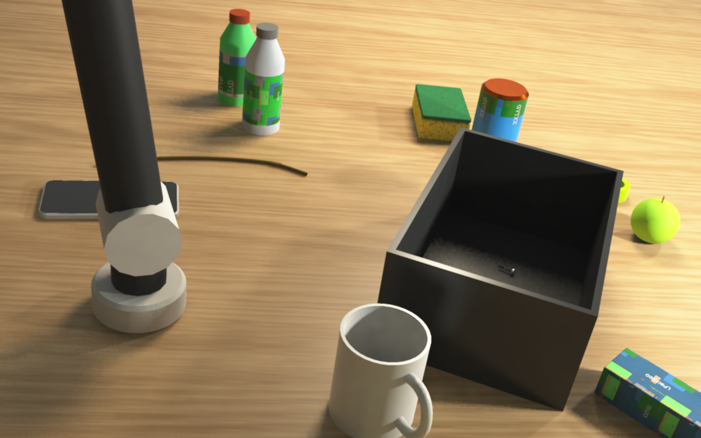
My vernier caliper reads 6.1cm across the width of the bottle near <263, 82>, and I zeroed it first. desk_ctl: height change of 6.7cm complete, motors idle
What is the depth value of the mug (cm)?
81.5cm
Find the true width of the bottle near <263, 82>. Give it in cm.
6.1cm
